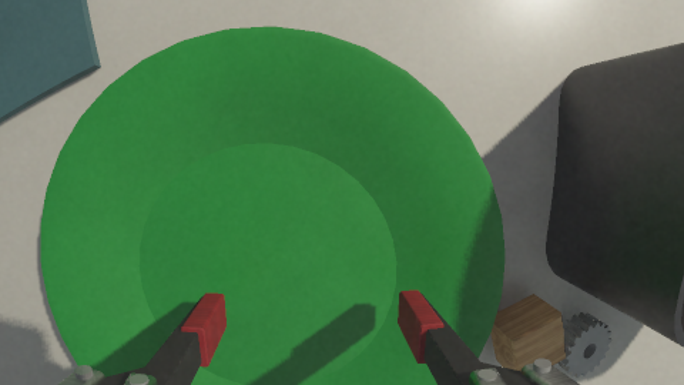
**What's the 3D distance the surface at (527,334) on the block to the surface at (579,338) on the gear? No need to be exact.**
4 cm

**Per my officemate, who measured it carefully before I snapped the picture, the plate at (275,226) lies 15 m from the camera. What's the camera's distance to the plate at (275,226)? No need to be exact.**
Roughly 15 cm. The 15 m figure must have the wrong number or unit.

